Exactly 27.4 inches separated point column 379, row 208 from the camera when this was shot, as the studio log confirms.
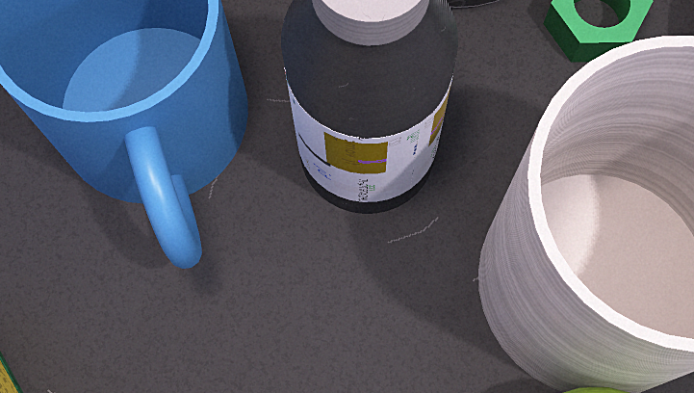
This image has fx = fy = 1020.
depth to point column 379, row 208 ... 27.4 inches
